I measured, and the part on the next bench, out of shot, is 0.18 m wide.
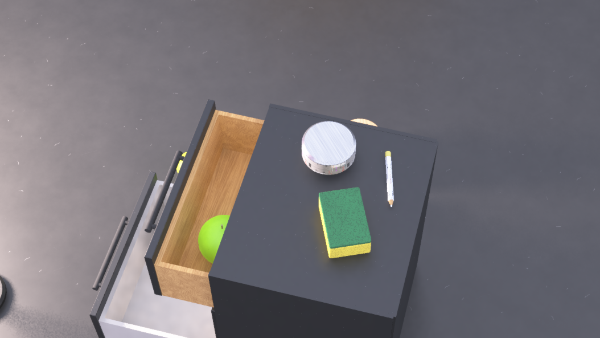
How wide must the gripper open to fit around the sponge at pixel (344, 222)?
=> Roughly 0.07 m
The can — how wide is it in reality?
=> Roughly 0.08 m
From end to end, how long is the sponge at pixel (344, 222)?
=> Roughly 0.1 m
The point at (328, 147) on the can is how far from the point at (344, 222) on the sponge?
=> Roughly 0.14 m
